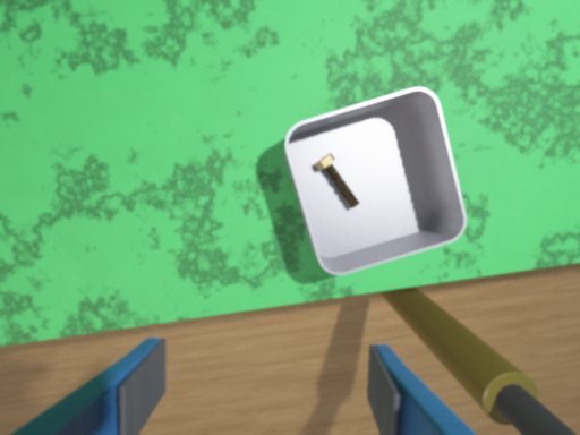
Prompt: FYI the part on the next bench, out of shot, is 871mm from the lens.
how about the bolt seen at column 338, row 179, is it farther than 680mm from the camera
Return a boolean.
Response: false

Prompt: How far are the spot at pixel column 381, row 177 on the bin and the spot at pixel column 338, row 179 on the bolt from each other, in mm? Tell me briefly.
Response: Approximately 70mm.

